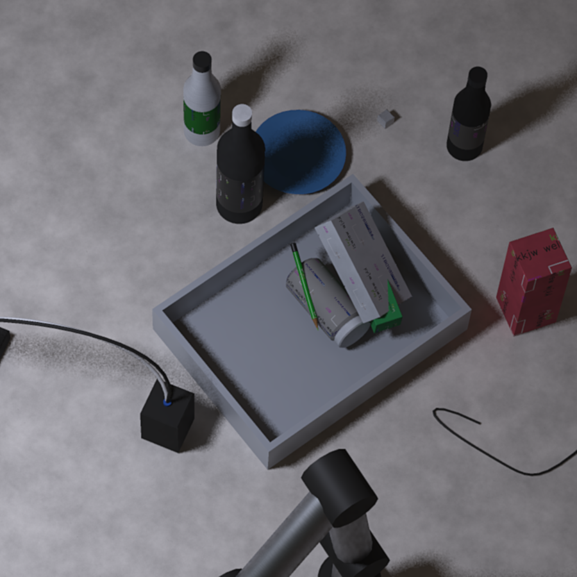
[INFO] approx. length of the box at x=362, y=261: 17 centimetres
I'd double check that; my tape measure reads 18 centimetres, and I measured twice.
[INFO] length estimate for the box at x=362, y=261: 18 centimetres
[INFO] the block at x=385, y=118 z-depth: 459 centimetres
